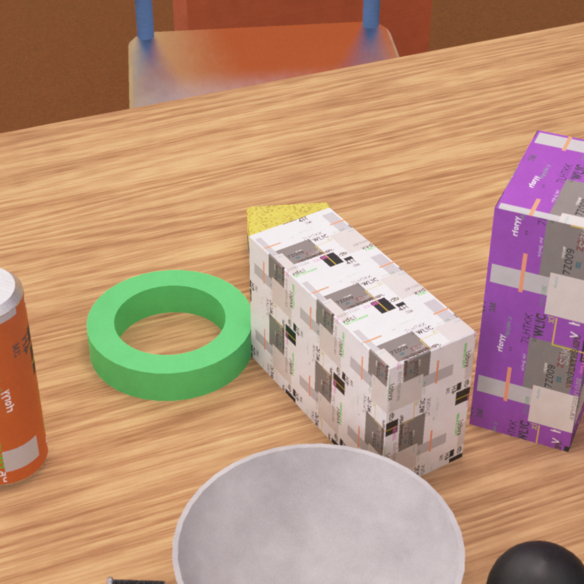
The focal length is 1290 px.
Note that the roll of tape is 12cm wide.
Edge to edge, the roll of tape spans 12cm.
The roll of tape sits 92.1cm from the camera.
